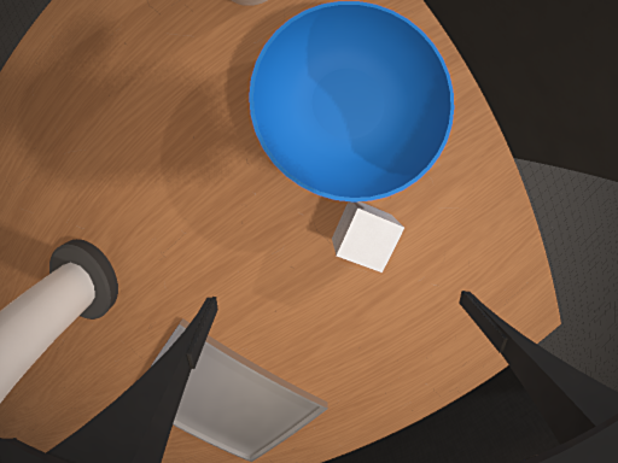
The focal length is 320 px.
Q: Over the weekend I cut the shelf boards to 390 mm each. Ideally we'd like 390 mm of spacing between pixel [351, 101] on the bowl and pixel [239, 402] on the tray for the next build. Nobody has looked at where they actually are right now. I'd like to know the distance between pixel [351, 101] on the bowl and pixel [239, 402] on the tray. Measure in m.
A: That's roughly 0.35 metres.
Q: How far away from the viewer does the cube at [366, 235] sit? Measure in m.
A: Around 0.237 metres.
